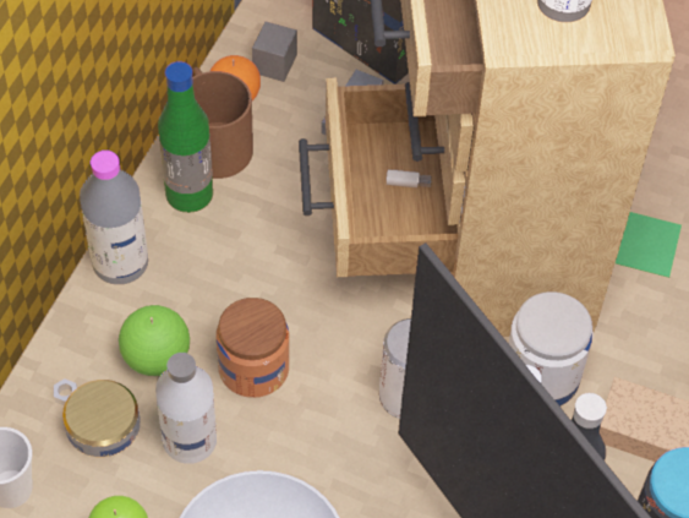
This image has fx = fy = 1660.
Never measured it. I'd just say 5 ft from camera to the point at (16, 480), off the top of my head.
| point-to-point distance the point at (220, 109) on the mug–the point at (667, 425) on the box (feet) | 2 |
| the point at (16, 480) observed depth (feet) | 6 |
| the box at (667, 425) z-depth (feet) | 6 |
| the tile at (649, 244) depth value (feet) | 7 |
